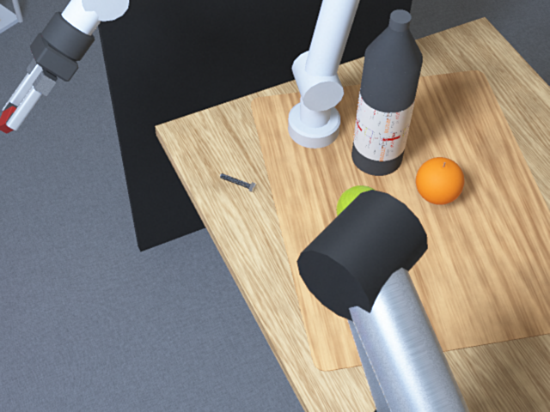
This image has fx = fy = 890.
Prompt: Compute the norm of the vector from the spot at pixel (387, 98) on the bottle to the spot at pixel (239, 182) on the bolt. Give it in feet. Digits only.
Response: 1

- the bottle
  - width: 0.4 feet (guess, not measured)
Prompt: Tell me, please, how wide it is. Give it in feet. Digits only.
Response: 0.3

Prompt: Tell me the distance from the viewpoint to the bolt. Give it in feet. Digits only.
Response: 4.9

